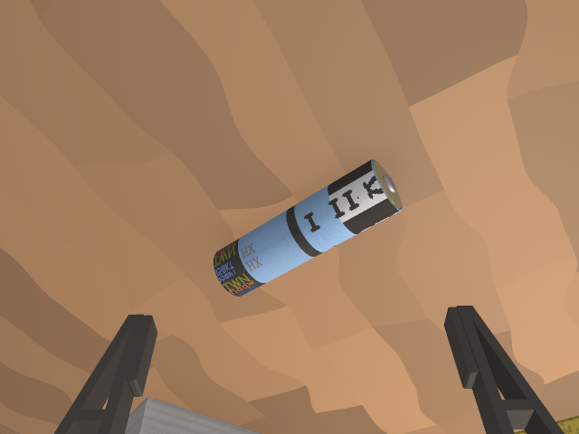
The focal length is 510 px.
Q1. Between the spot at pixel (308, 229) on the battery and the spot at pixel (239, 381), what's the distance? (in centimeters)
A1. 11.7cm

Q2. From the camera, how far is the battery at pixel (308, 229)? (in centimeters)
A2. 15.9cm

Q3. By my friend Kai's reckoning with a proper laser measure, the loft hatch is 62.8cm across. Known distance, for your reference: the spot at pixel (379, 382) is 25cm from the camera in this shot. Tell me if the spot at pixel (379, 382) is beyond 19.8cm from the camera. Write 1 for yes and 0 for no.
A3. 1

